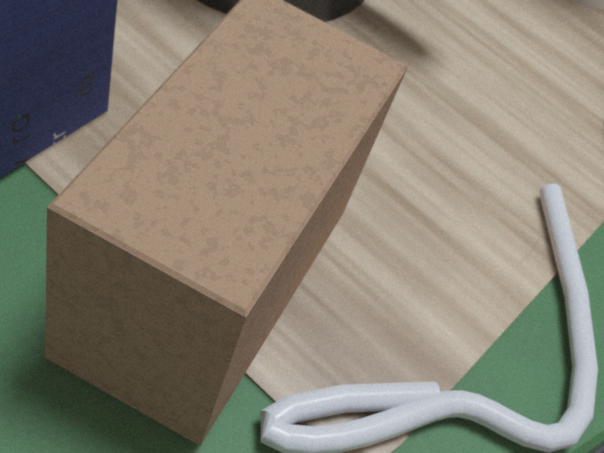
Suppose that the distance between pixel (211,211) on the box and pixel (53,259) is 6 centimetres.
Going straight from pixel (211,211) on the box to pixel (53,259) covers 6 centimetres.
